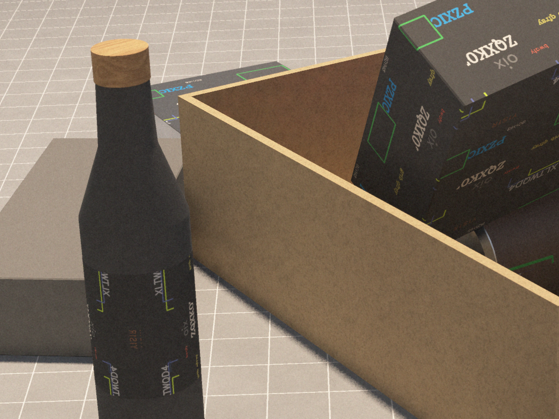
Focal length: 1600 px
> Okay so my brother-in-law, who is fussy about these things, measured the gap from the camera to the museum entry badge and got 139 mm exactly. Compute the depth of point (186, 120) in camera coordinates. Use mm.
Close to 1095 mm.
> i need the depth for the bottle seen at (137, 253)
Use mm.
840 mm, roughly.
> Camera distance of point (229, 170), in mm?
1056 mm, roughly.
